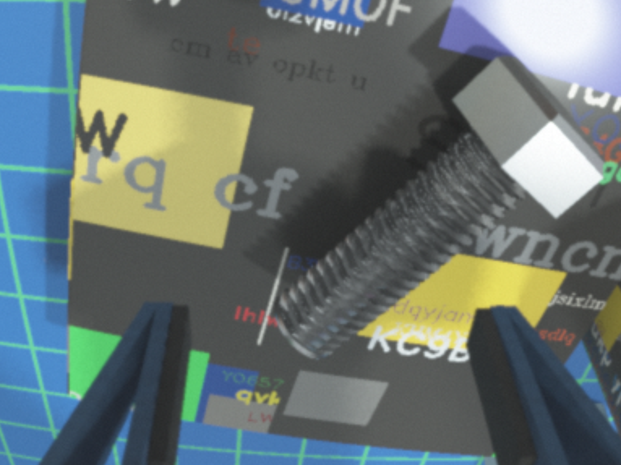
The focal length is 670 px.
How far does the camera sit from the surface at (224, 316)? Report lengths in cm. 18.4
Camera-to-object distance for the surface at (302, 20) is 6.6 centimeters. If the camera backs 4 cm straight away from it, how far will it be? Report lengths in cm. 10.6
